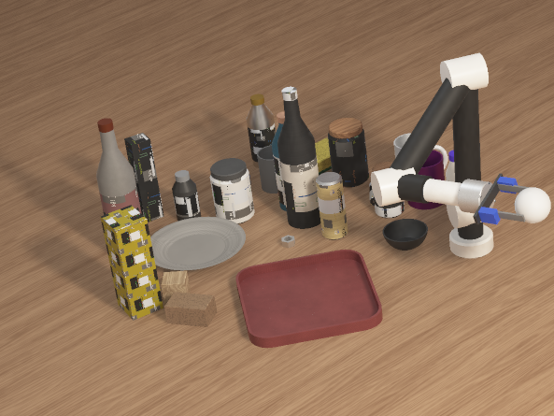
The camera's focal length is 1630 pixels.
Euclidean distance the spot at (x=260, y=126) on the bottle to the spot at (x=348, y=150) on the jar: 0.23 m
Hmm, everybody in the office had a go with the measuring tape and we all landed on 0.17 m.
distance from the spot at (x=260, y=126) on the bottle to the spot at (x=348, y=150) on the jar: 0.17 m
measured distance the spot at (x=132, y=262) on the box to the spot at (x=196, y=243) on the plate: 0.22 m
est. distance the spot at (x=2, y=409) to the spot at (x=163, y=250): 0.41 m
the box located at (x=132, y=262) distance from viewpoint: 2.28 m
